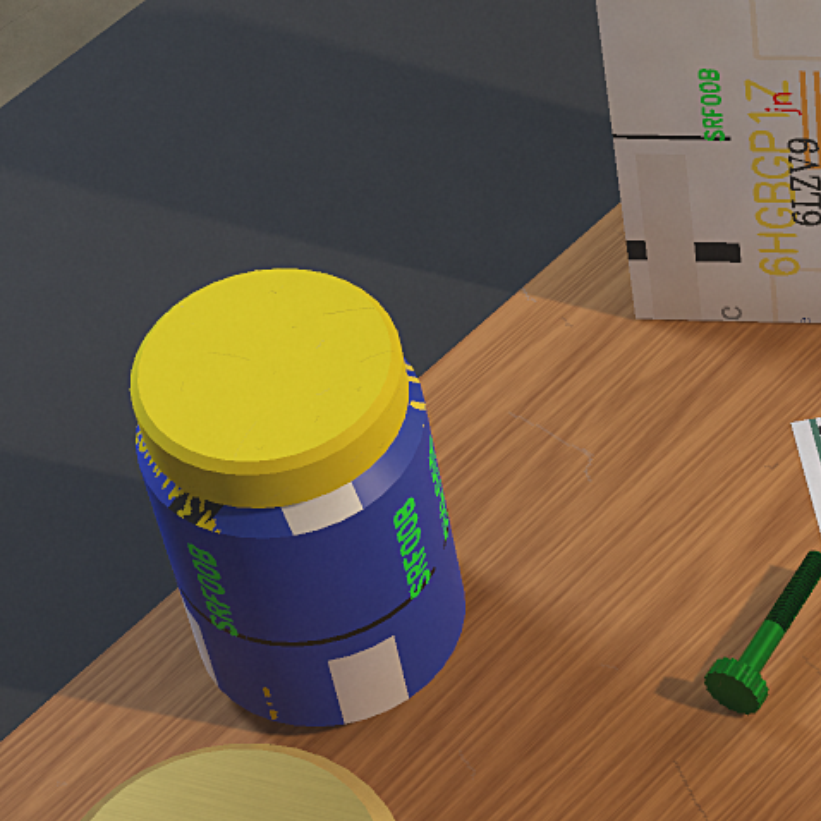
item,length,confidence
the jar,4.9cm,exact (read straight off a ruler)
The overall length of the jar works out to 4.9cm.
